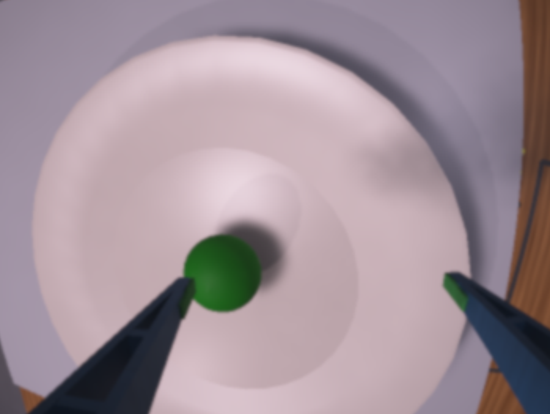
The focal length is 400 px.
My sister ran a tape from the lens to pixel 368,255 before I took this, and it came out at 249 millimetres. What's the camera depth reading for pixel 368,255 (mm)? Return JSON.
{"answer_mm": 249}
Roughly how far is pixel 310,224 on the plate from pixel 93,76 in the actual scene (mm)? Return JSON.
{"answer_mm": 202}
